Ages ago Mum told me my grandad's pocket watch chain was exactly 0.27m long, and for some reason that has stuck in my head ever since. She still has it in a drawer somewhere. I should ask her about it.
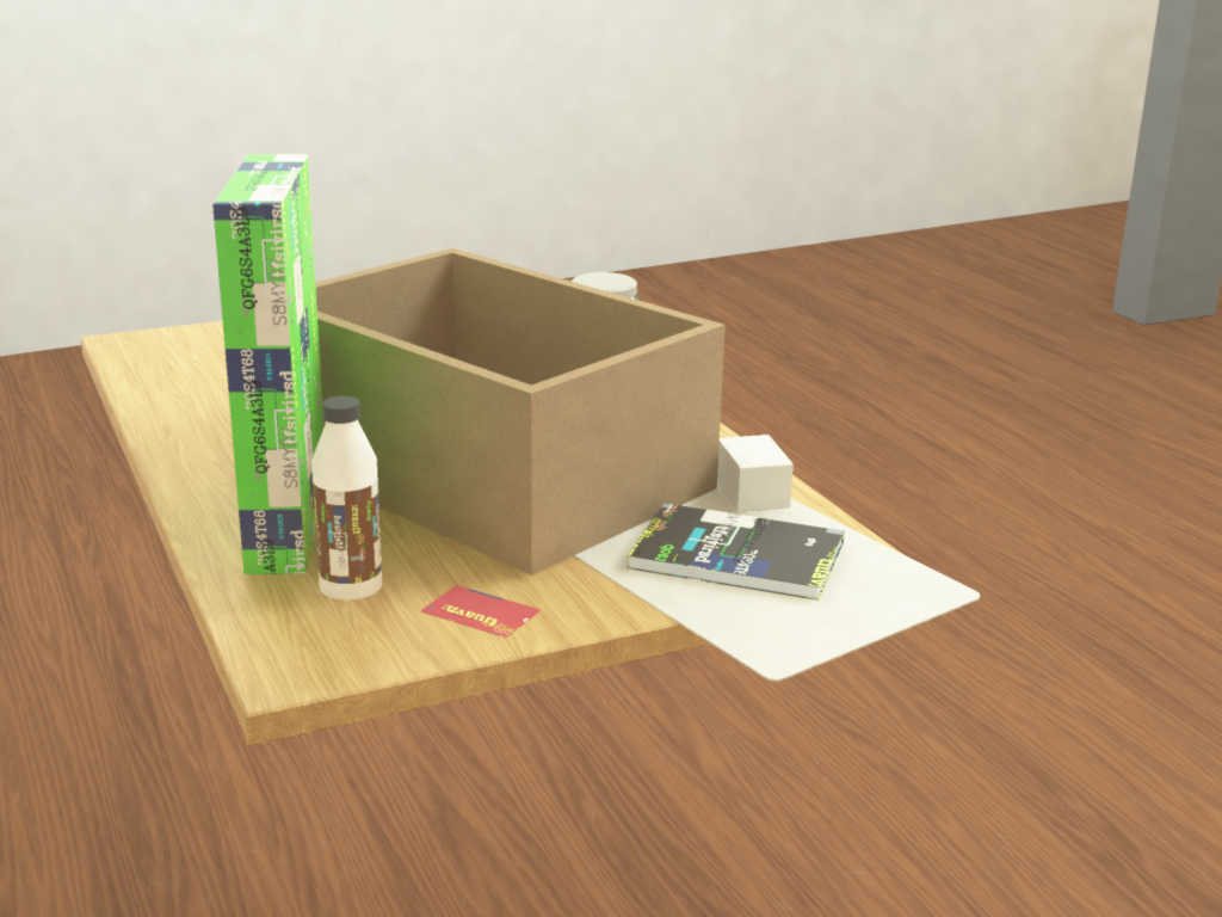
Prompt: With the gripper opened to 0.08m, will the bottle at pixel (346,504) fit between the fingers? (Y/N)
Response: Y.

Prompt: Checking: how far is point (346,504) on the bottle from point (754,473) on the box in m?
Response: 0.4

